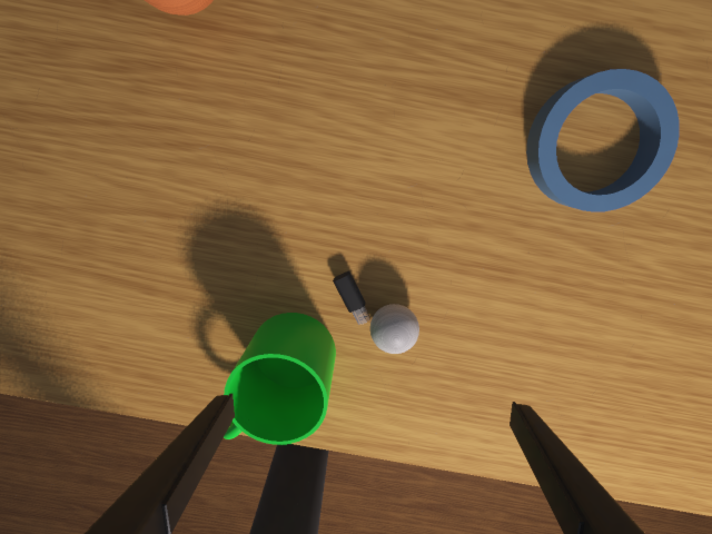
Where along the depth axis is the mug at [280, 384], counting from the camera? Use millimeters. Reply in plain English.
Maybe 390 mm.
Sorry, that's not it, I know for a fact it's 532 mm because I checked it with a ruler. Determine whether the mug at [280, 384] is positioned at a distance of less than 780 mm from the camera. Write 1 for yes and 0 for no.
1
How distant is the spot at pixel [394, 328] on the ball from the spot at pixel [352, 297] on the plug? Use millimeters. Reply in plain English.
65 mm
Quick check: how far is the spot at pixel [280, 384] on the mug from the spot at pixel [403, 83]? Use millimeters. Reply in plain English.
It comes to 394 mm.
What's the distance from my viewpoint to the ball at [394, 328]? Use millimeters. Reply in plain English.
450 mm from the camera.
